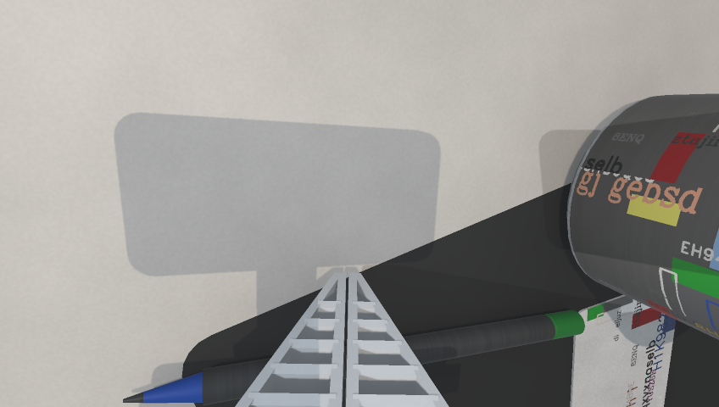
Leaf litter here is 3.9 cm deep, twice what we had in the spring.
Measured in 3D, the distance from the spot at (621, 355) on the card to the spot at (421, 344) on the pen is 10 cm.
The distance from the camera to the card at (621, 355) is 15 cm.
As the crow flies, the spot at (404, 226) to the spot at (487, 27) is 6 cm.
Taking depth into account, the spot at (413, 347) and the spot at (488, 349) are 3 cm apart.
